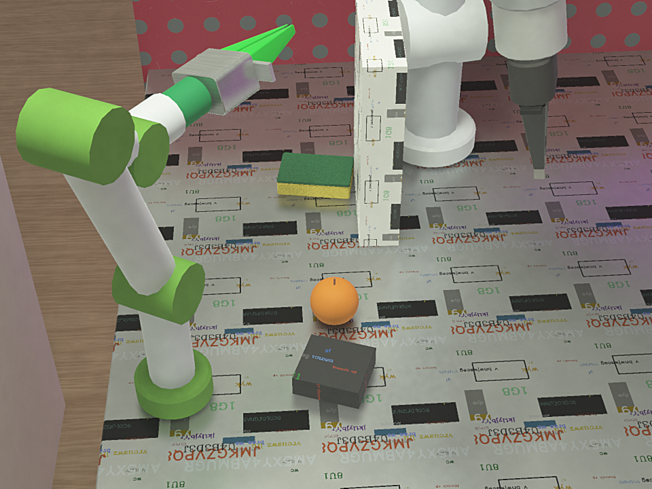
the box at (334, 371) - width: 0.08 m.
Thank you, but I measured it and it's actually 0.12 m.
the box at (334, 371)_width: 0.12 m.
